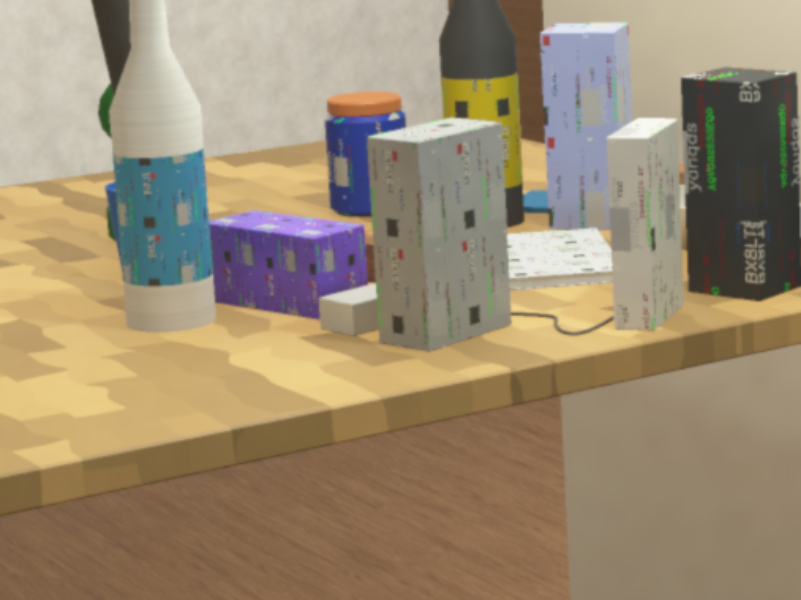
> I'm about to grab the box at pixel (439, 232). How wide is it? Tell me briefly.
My estimate is 0.11 m.
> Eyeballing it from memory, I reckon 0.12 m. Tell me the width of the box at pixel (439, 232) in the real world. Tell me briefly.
roughly 0.11 m
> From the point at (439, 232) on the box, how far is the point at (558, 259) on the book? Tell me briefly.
Approximately 0.29 m.
